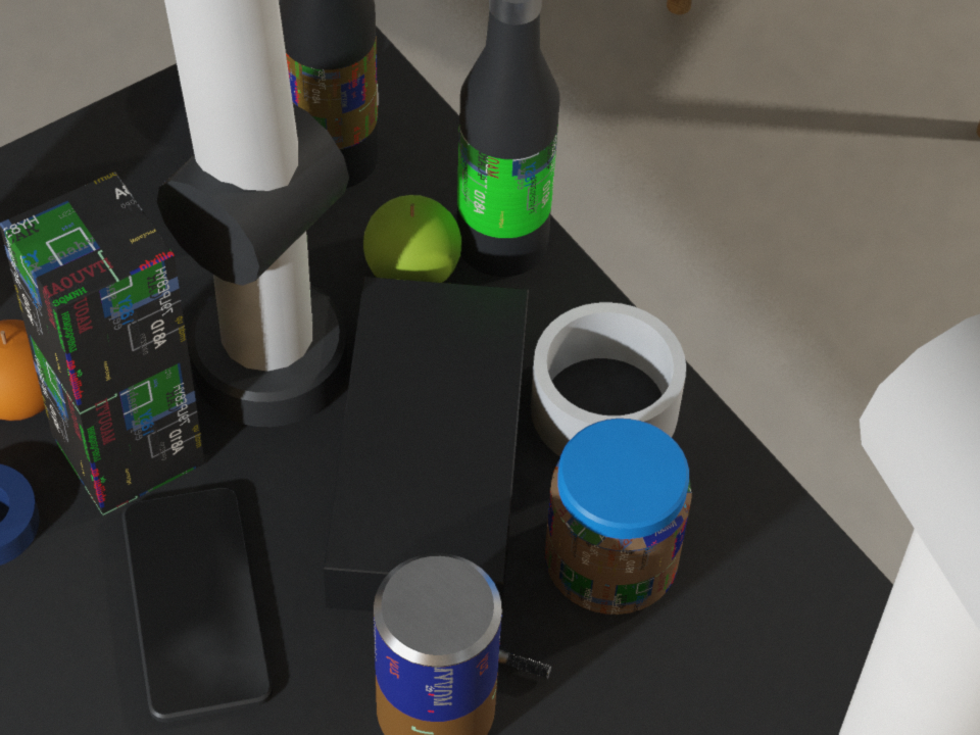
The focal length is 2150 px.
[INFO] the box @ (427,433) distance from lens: 125.8 cm
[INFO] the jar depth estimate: 116.8 cm
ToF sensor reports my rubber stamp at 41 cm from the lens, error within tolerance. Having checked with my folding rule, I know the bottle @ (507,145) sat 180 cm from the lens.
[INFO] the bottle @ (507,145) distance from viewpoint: 180 cm
